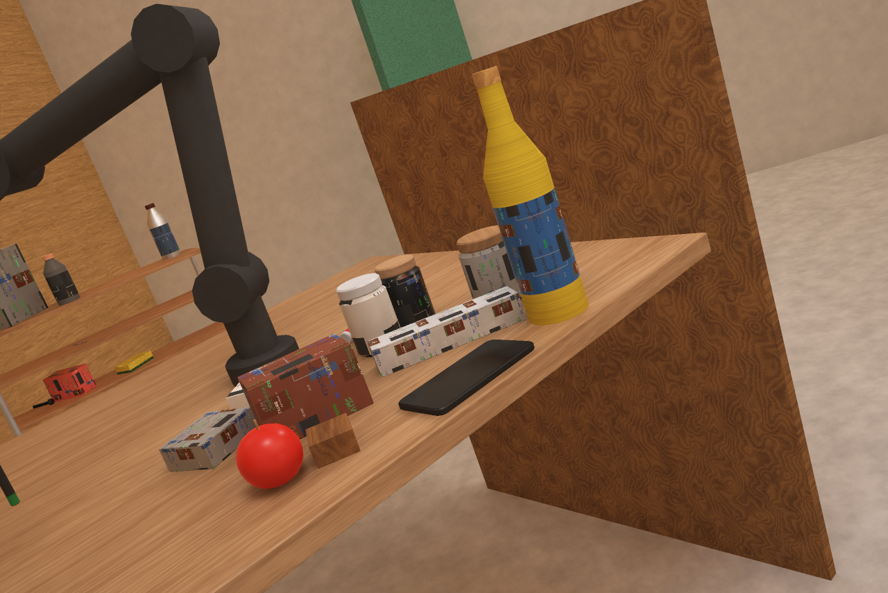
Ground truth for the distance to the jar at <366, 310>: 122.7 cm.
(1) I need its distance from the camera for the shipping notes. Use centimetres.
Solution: 122.7 cm
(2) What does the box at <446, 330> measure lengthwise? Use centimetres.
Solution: about 23.5 cm
